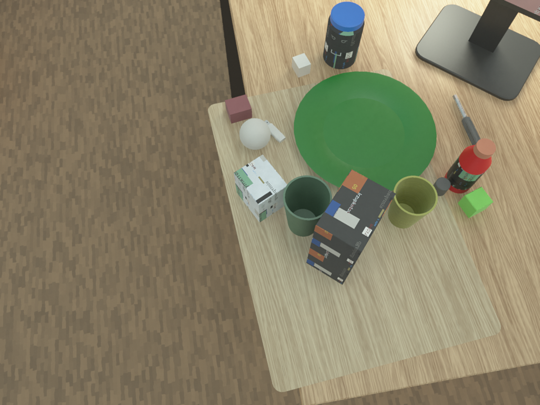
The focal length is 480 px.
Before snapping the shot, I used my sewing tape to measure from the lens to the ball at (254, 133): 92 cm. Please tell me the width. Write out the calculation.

Depth = 92.0 cm (your figure)
Edges: (239, 134), (270, 134)
Size in pixels = 270 - 239 = 31 px
Physical size = depth * size in pixels / focal length = 92.0 * 31 / 480 = 5.9 cm
